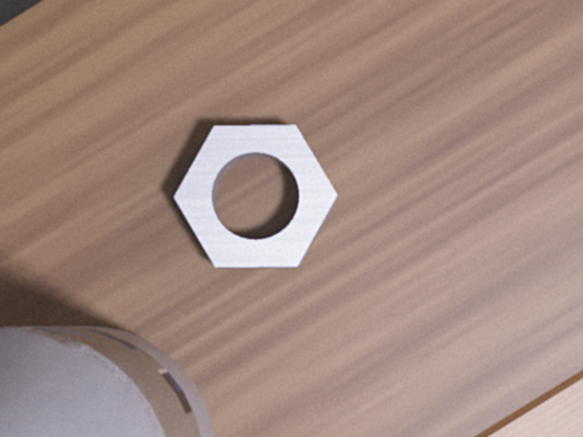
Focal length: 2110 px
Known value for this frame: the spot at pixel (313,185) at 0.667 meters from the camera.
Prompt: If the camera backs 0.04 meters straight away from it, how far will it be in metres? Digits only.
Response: 0.707

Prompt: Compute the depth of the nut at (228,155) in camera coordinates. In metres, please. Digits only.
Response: 0.668

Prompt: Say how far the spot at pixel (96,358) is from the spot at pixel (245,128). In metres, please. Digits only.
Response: 0.168

